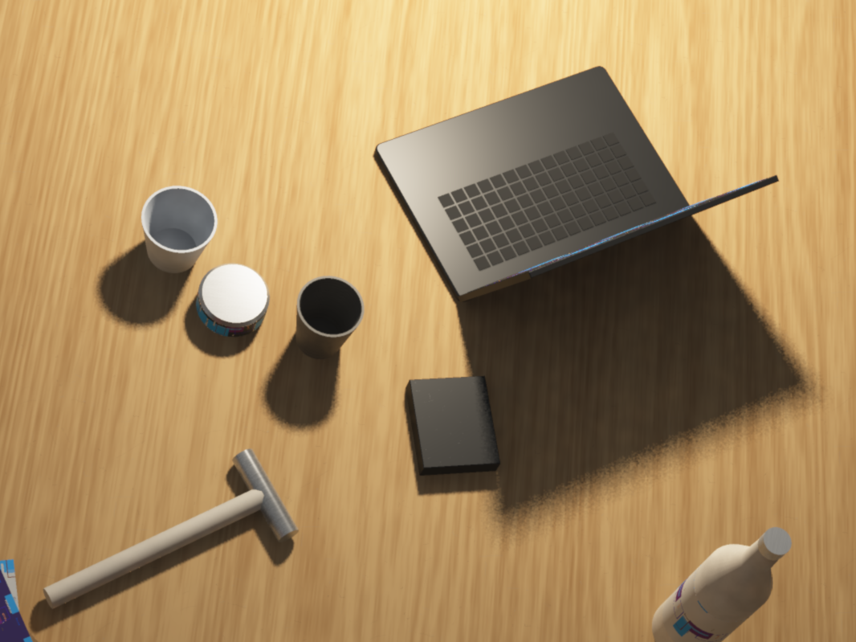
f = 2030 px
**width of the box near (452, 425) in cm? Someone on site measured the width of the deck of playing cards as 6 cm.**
Roughly 10 cm.

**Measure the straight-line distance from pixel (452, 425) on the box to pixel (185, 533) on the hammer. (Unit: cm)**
It's about 34 cm.

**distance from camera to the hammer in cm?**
The depth is 226 cm.

